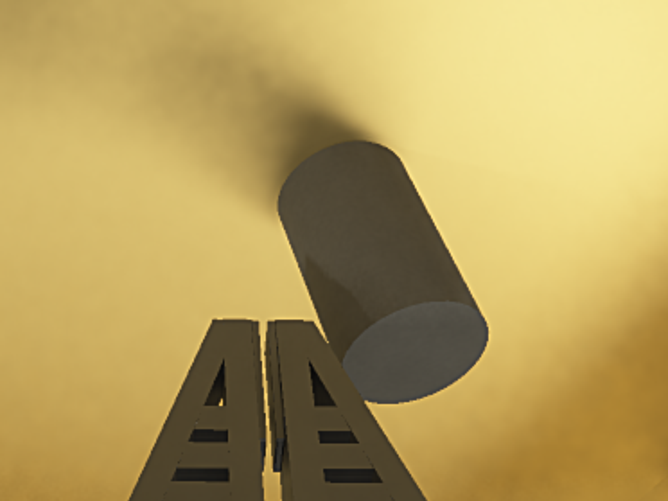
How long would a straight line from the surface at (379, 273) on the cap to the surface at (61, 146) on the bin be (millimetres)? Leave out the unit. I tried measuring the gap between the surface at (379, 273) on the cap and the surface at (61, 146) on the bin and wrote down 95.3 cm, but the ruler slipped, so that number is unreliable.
42

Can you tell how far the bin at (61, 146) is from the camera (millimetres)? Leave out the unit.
135

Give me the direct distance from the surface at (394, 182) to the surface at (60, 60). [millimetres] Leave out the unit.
45

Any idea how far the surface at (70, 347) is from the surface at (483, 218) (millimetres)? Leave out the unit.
63

